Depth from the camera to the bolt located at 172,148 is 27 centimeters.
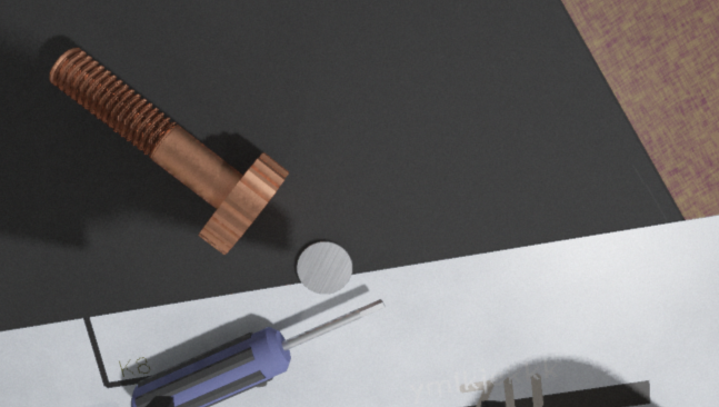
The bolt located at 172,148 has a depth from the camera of 27 centimeters.
